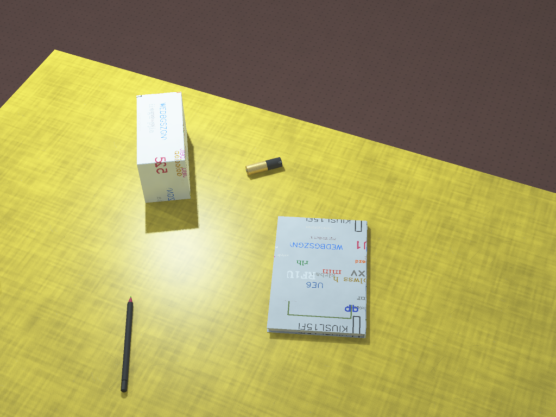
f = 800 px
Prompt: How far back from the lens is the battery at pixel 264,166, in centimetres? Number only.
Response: 111

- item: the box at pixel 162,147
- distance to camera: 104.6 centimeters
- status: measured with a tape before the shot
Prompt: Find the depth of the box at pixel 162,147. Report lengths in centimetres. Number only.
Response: 104.6

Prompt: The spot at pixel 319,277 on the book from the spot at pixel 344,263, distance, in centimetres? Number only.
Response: 3.9

